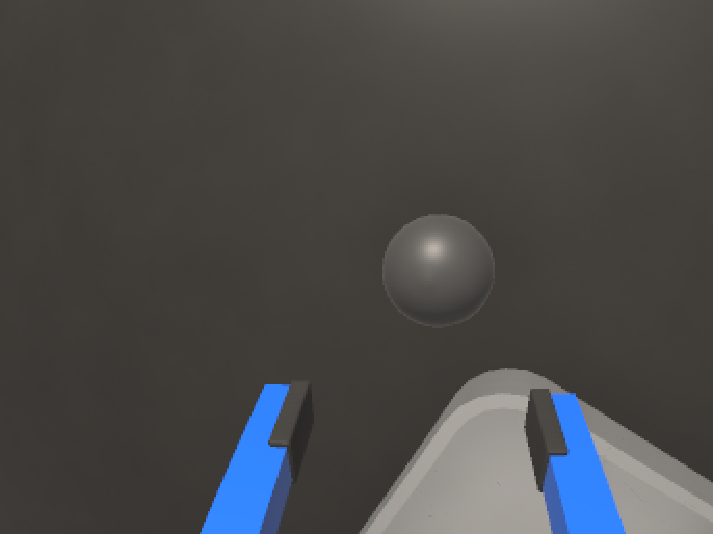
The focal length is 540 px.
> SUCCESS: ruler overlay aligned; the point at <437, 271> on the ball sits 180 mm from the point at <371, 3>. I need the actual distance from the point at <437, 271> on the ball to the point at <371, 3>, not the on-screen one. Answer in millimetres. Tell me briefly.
It comes to 180 mm.
